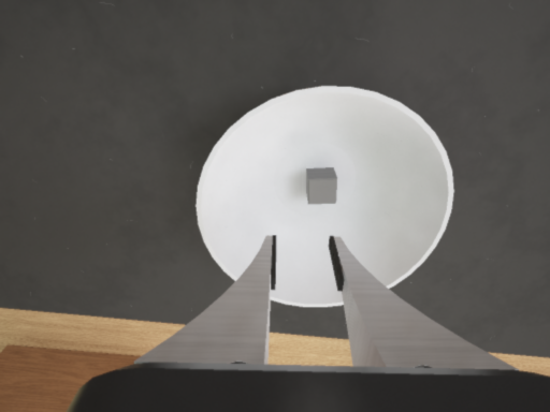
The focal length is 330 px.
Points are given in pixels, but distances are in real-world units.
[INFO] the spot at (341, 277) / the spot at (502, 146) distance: 0.217 m
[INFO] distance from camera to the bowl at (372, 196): 0.265 m
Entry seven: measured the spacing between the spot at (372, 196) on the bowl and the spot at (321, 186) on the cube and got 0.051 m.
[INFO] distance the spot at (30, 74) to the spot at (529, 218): 0.41 m
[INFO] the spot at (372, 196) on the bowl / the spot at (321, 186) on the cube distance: 0.051 m
